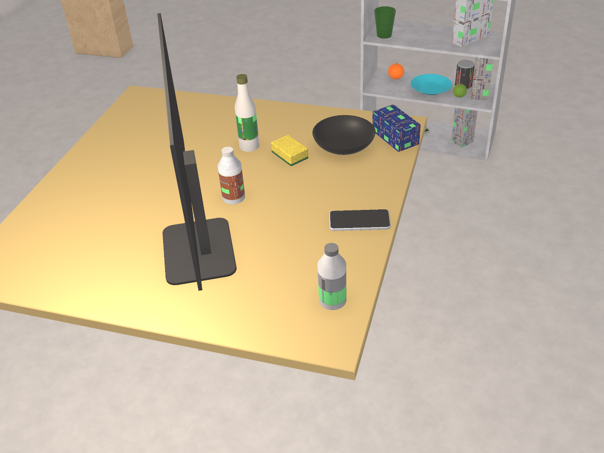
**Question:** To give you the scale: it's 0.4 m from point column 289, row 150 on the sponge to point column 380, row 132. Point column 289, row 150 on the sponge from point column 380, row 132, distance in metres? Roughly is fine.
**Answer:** According to the information above, 0.4 m.

